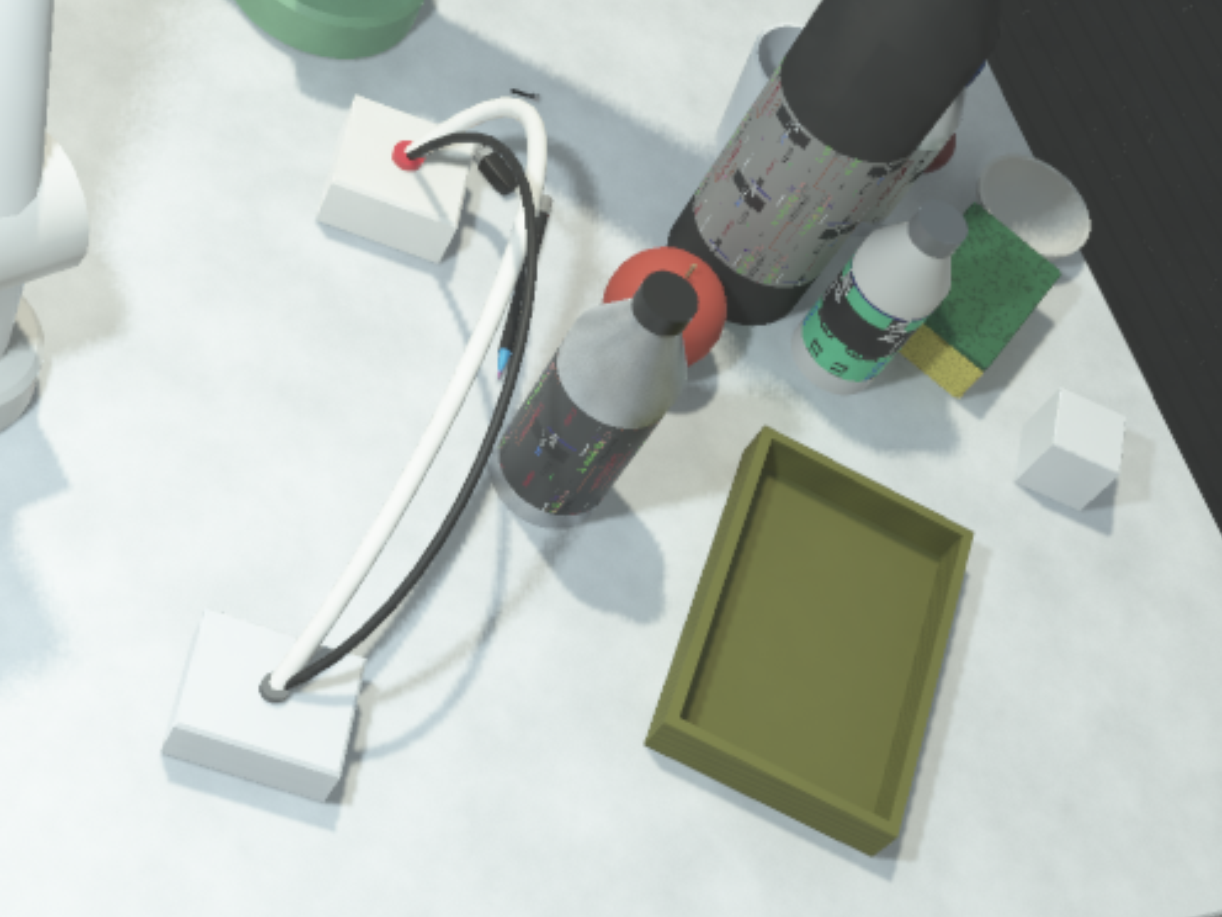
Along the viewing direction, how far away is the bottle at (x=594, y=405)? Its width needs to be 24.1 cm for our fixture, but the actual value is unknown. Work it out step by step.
Real span ≈ 6.0 cm
Opposite edges: (550, 363), (650, 430)
Span in pixels = √((650 − 550)² + (430 − 363)²) = 120 px
Focal length ≈ 2210 px
Distance = focal length × real span / span in pixels = 2210 × 6.0 / 120 = 110.5 cm
